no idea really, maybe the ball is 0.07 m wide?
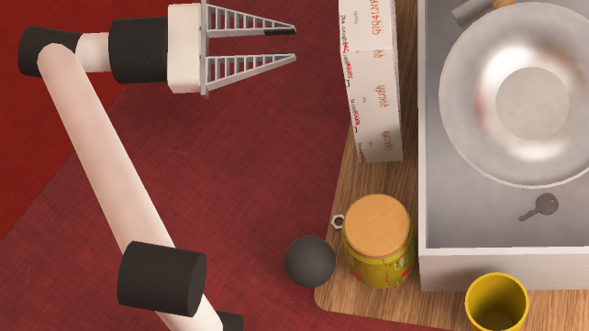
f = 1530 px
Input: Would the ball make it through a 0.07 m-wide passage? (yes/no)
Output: Yes
